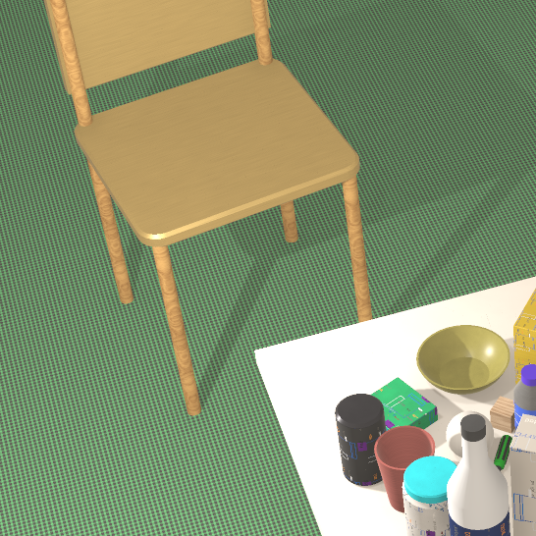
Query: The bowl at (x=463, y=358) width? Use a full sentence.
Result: In reality, the bowl at (x=463, y=358) is 0.13 m wide.
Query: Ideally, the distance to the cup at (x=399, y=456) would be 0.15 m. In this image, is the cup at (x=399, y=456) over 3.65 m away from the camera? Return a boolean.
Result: False
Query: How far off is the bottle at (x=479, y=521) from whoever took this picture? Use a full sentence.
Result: Measured from the camera, the bottle at (x=479, y=521) is 2.34 m away.
